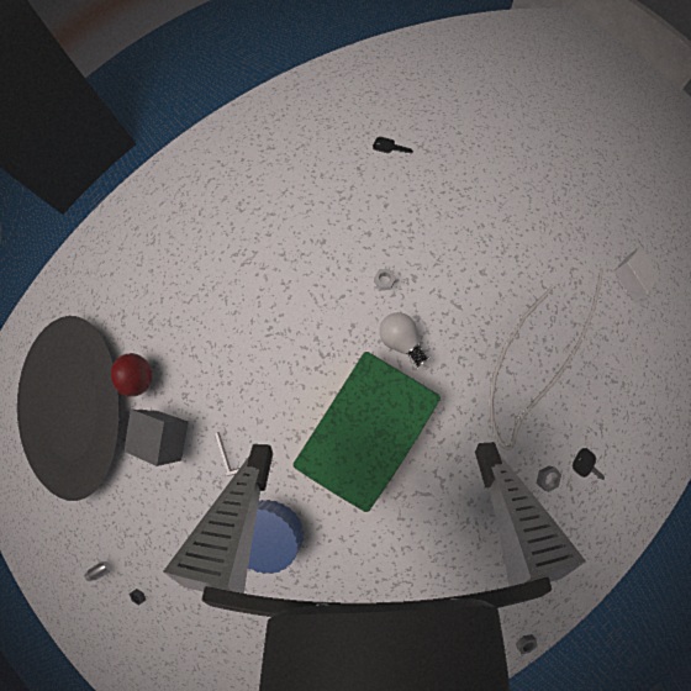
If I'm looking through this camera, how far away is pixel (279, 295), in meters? 0.279
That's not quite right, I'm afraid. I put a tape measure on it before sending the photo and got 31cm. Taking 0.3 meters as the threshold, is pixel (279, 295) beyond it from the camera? yes
